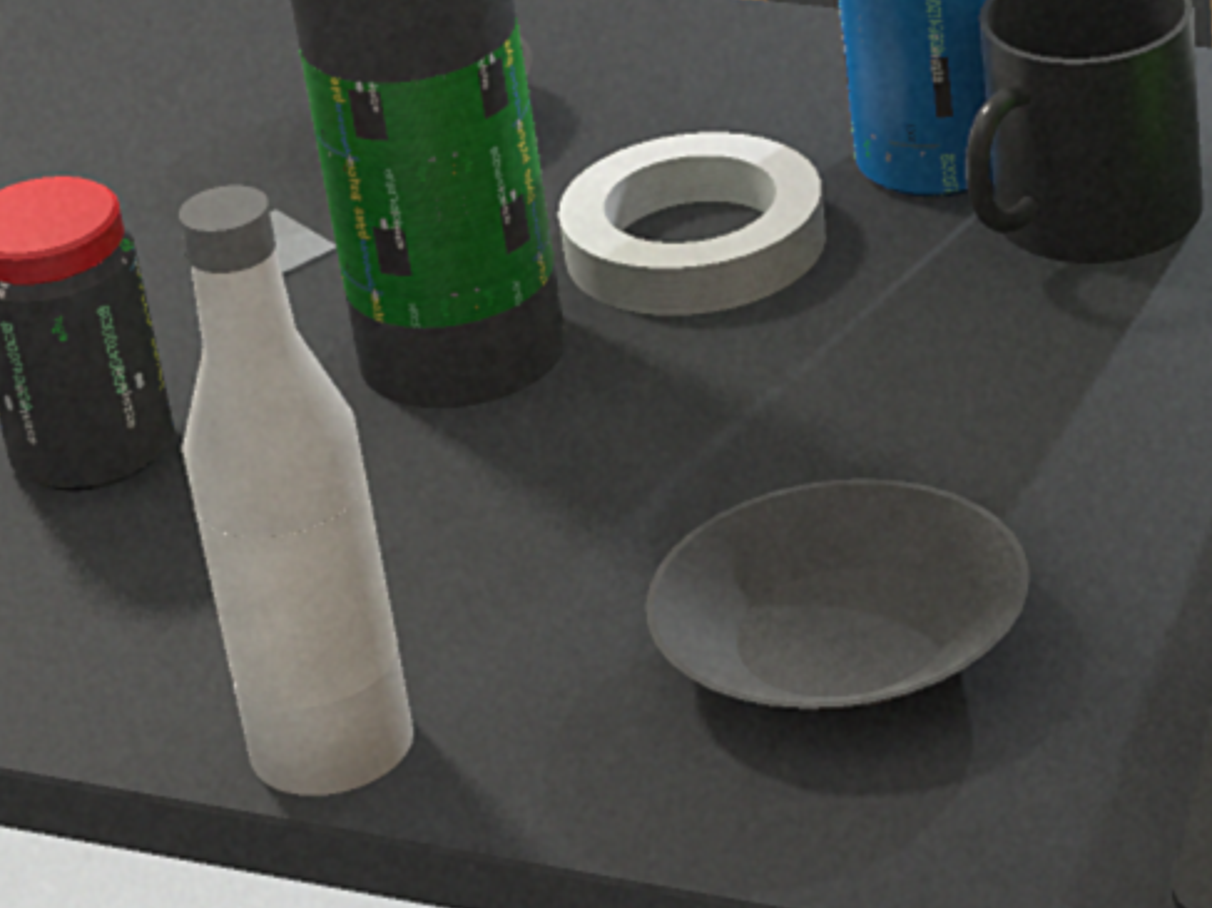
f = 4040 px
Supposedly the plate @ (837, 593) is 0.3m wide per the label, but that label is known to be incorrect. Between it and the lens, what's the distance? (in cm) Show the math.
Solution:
Real span ≈ 14.4 cm
Opposite edges: (647, 619), (1027, 571)
Span in pixels = √((1027 − 647)² + (619 − 571)²) = 383 px
Distance = focal length × real span ÷ span in pixels = 4040 × 14.4 ÷ 383 = 151.9 cm
